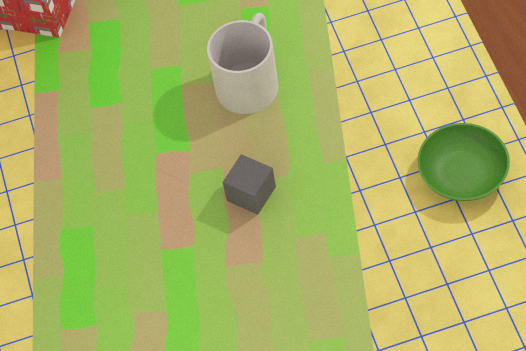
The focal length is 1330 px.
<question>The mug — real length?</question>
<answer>0.12 meters</answer>
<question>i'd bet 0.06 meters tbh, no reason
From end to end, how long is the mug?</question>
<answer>0.12 meters</answer>
